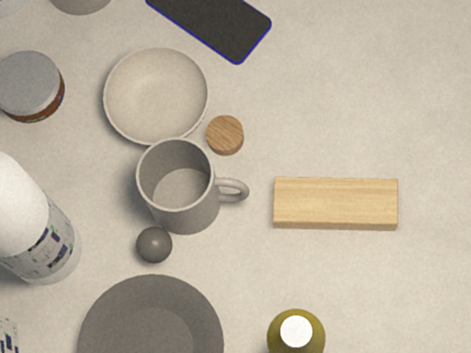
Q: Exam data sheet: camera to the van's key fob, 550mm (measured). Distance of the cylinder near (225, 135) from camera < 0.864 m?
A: No
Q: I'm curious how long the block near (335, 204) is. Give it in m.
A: 0.14 m
